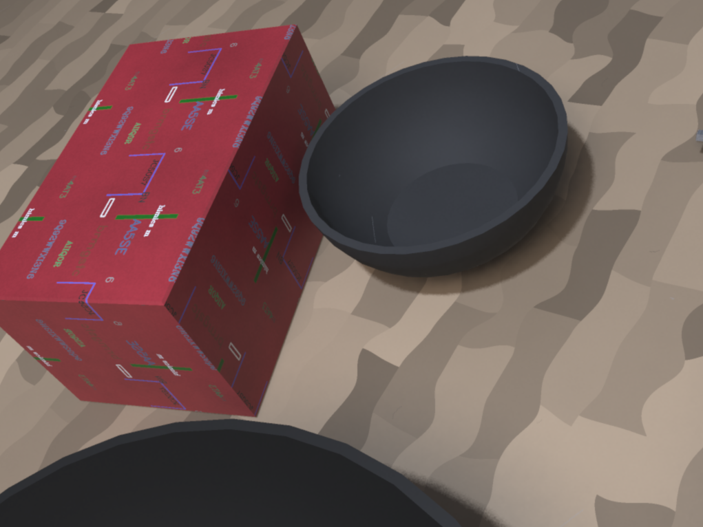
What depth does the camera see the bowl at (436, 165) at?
33.9 cm
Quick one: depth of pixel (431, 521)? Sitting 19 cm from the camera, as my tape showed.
19 cm
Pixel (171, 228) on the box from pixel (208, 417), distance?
7.5 cm
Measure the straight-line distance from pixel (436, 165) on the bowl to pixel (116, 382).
14.6 cm
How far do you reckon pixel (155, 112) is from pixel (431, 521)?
19 cm
